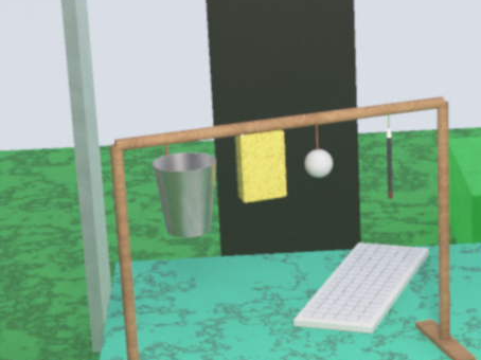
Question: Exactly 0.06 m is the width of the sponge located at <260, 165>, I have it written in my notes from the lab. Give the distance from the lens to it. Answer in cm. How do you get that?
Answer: Real span ≈ 6.0 cm (given)
Opposite edges: (236, 167), (284, 164)
Span in pixels = √((284 - 236)² + (167 - 164)²) = 48 px
Focal length ≈ 1630 px
Distance = focal length · real span / span in pixels = 1630 · 6.0 / 48 = 203.8 cm
